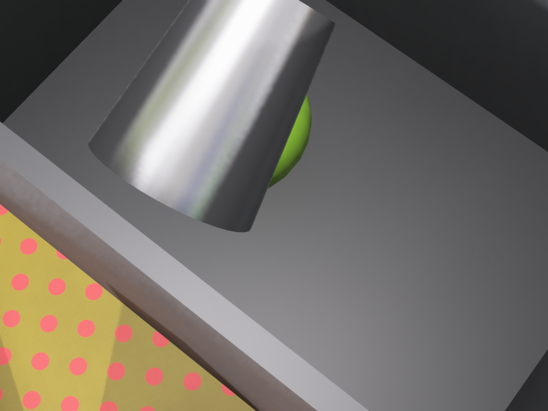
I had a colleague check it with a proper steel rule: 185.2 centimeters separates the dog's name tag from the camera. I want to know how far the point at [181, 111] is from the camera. 32.8 centimeters
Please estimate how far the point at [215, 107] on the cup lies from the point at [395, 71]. 17.4 centimeters
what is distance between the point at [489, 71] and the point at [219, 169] 16.9 centimeters
